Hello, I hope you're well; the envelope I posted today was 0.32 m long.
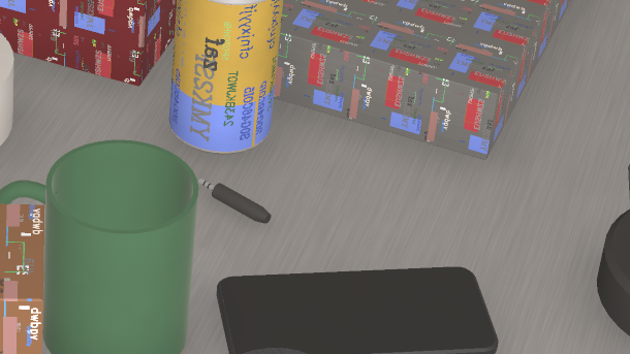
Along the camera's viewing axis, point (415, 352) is 1.27 m out.
